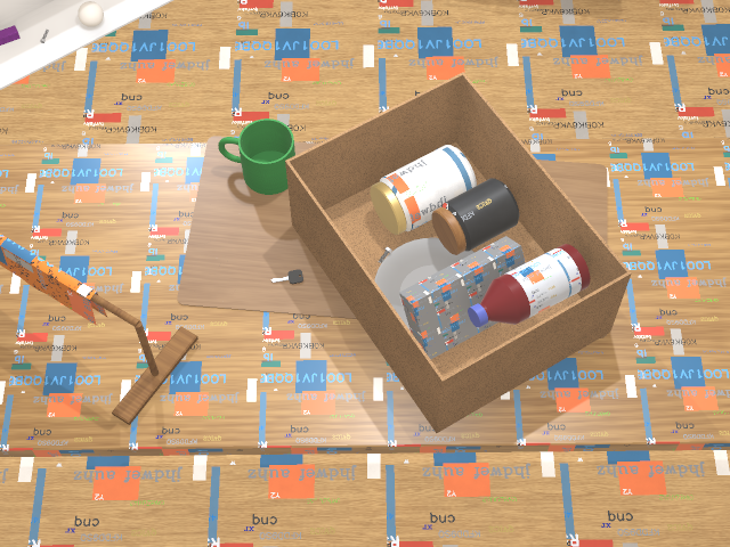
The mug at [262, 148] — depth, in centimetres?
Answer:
196 centimeters.
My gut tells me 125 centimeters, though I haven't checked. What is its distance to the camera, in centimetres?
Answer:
196 centimeters.
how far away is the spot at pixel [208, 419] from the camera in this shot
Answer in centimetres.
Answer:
175 centimeters.
